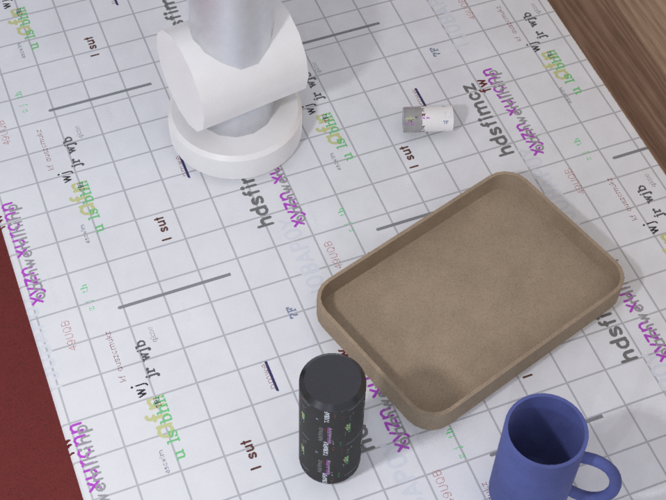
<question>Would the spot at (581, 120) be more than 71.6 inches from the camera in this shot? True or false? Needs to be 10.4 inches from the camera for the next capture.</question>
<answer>false</answer>
